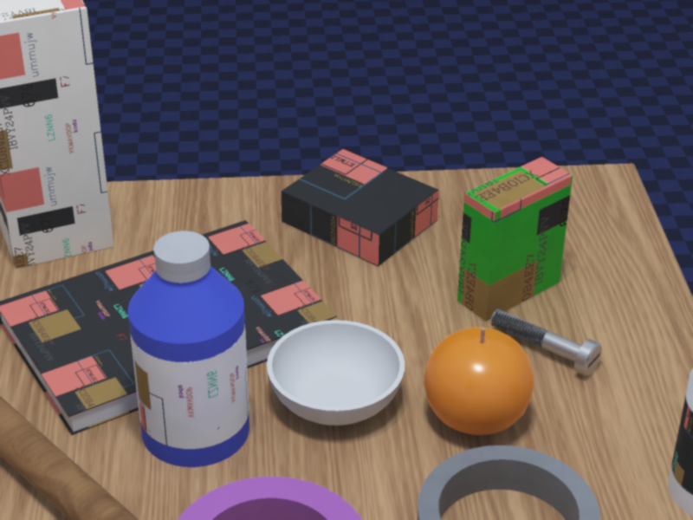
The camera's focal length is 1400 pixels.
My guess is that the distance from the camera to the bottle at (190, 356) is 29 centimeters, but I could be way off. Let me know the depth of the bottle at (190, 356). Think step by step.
Actual size ≈ 6.3 cm
Endpoints: (133, 352), (245, 346)
Size in the image = √((245 - 133)² + (352 - 346)²) = 112 px
Depth = focal length × actual size / size in the image = 1400 × 6.3 / 112 = 78.8 cm
